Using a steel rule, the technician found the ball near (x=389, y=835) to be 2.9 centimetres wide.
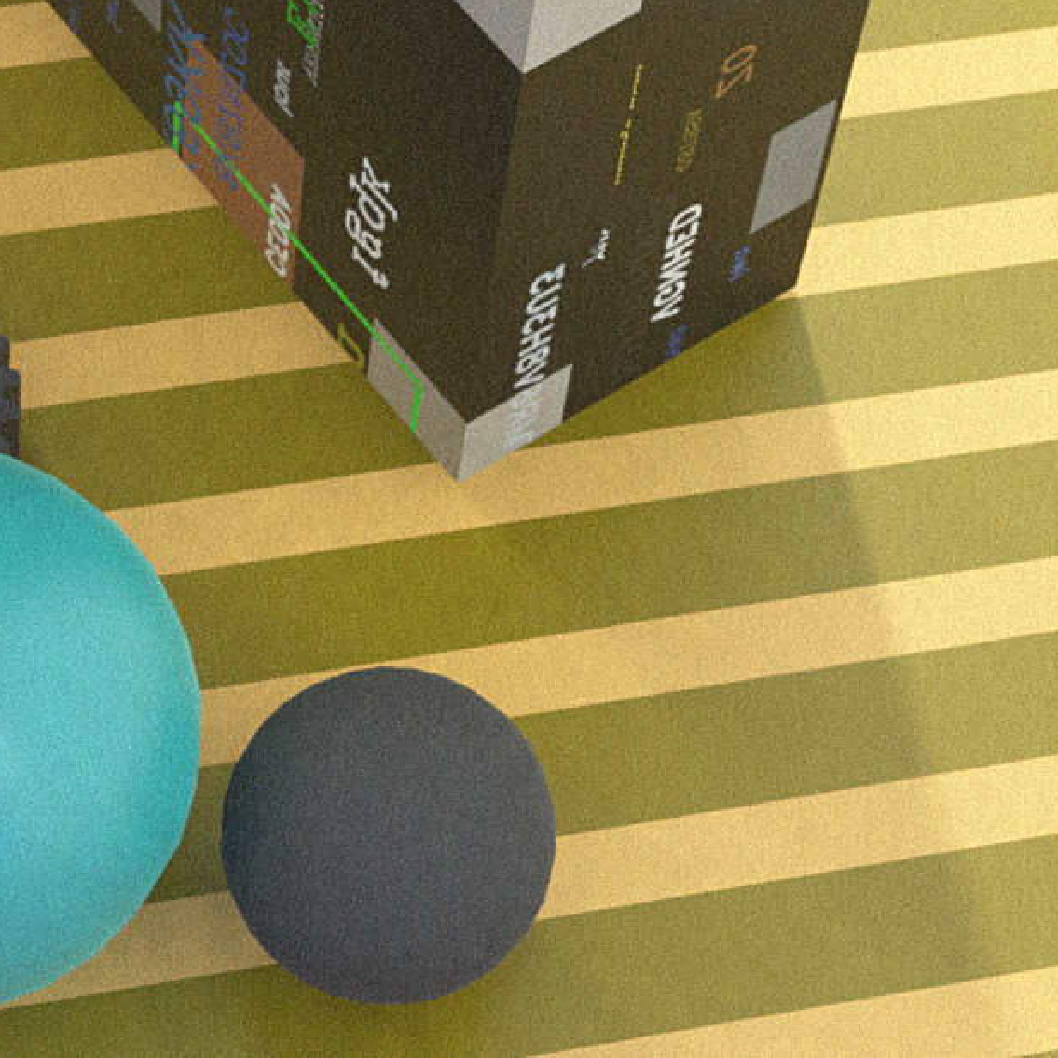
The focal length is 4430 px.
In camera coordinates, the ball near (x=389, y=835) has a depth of 37.7 centimetres.
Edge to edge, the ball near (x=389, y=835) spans 2.9 centimetres.
